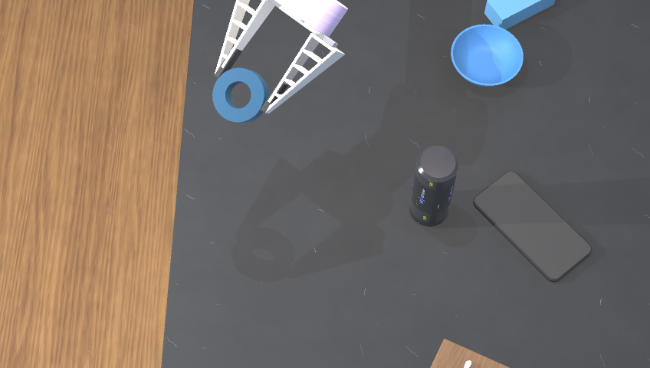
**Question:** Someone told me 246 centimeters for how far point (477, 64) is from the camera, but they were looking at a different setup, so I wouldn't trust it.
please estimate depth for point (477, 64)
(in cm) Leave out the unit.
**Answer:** 220

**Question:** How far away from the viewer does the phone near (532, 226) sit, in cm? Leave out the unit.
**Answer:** 207

